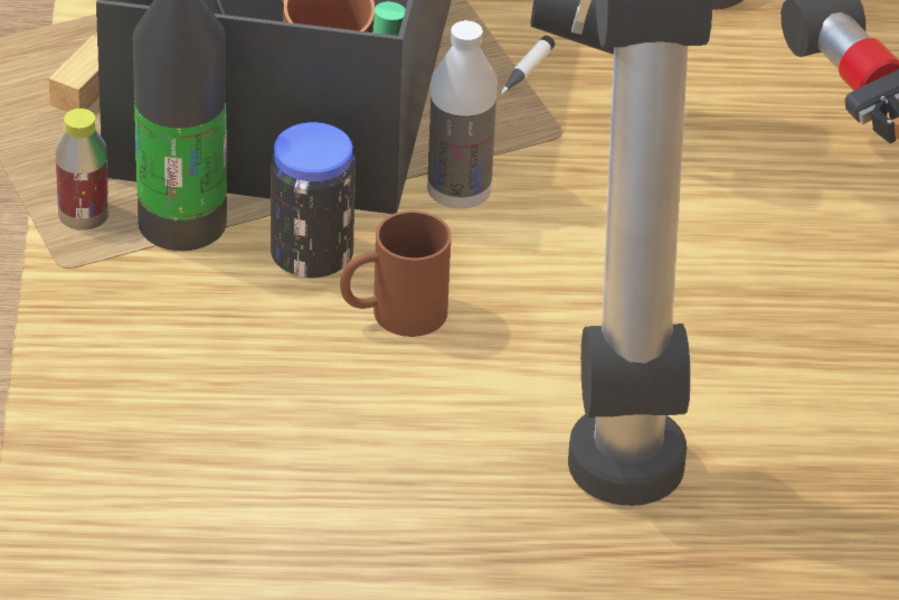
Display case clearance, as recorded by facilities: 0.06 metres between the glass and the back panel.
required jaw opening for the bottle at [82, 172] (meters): 0.05
